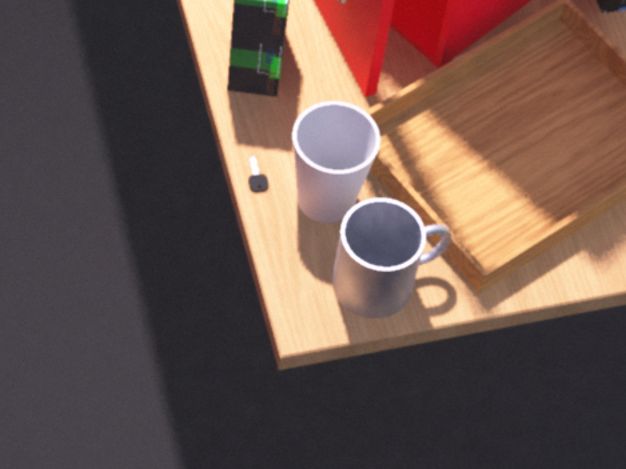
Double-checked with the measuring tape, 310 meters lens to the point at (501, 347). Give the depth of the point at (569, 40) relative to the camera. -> Around 2.05 meters.
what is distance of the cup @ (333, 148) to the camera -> The camera is 1.89 meters from the cup @ (333, 148).
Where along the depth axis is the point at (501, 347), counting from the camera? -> About 2.68 meters, going by the photo. Is 310 meters a typo?
